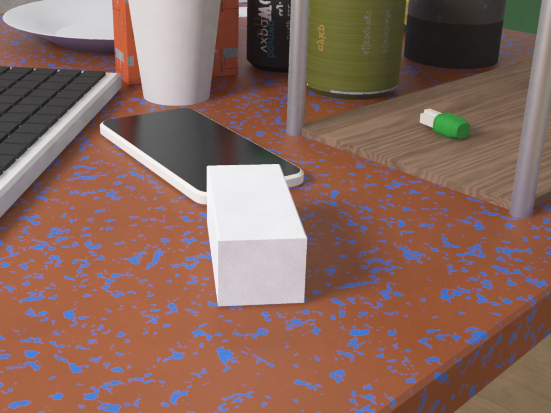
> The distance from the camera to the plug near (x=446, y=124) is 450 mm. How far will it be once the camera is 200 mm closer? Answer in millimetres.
250 mm
